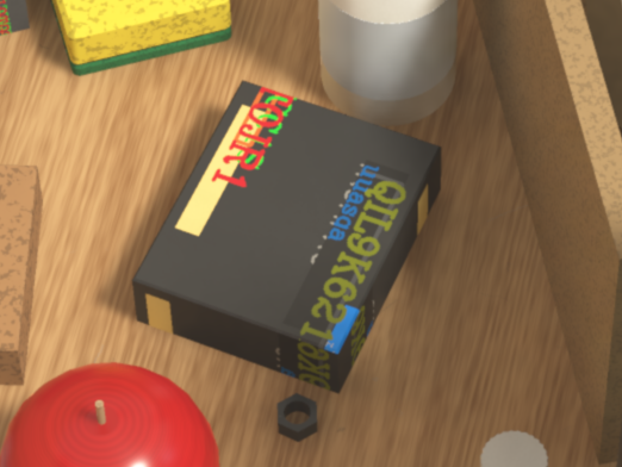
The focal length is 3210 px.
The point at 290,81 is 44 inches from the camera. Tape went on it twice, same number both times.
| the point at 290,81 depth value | 44 inches |
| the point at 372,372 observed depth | 41.4 inches |
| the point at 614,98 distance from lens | 42.7 inches |
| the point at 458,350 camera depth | 41.5 inches |
